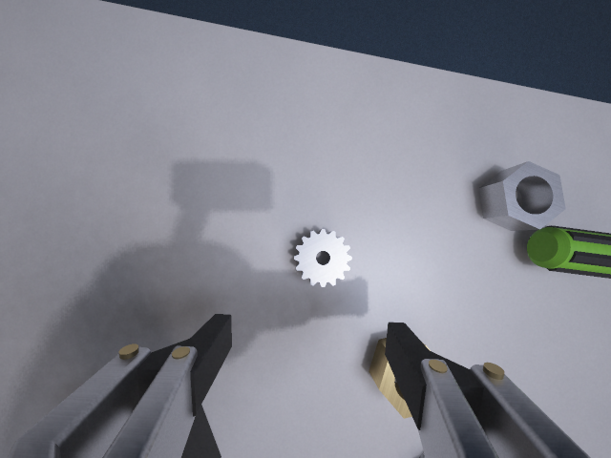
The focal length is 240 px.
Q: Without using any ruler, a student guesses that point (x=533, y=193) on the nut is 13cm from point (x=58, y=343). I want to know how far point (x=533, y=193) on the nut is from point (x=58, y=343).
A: 28cm
